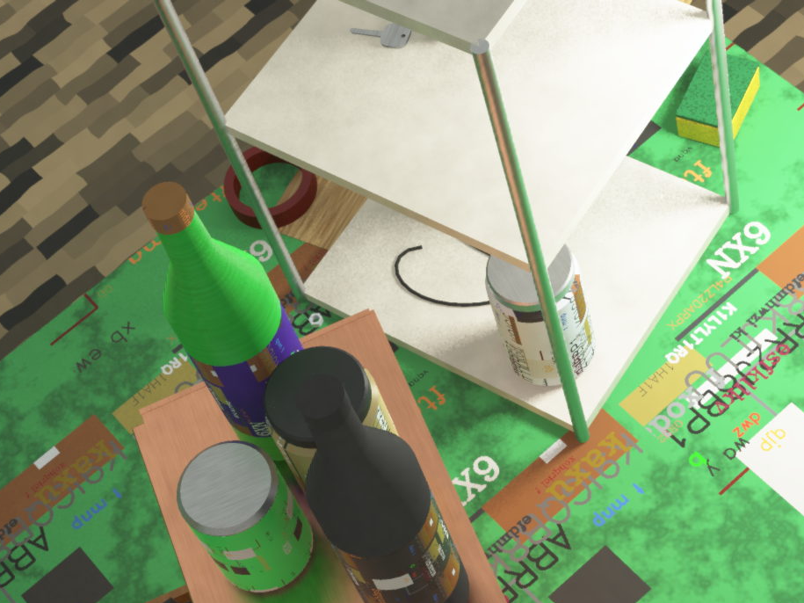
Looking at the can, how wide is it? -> 0.07 metres
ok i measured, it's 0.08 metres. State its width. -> 0.08 metres
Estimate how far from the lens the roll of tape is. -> 2.22 metres
